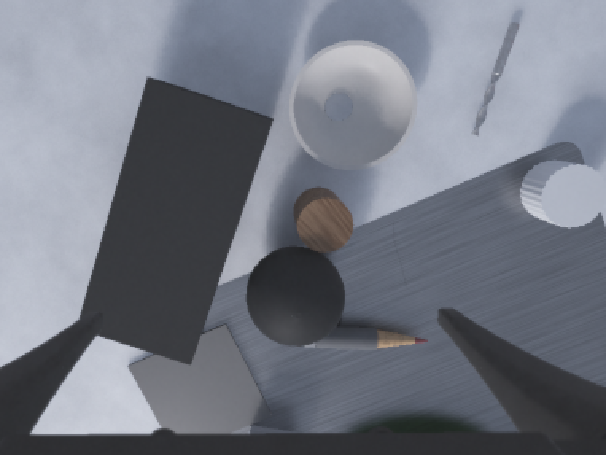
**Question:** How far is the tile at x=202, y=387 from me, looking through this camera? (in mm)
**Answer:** 384

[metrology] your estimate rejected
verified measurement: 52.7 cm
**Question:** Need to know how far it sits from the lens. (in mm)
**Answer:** 527

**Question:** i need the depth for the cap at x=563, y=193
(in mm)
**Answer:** 471

